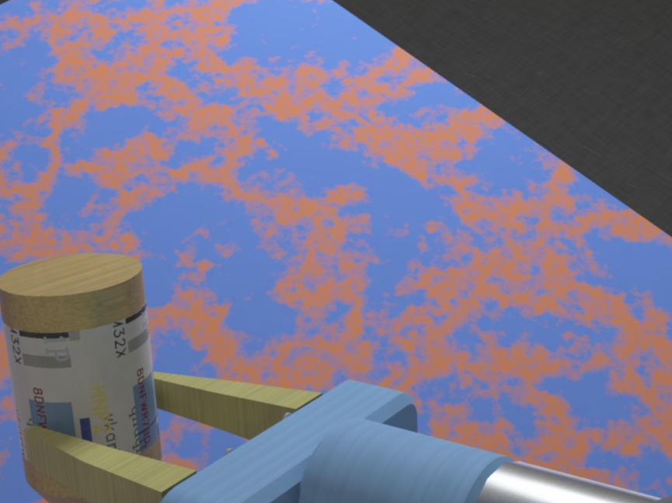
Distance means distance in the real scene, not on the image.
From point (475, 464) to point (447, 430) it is 32 centimeters.
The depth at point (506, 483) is 32 centimeters.
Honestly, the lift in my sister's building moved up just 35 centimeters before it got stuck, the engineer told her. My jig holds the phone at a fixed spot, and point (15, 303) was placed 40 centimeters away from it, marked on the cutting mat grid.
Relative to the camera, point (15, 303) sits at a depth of 40 centimeters.
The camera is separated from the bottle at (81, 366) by 40 centimeters.
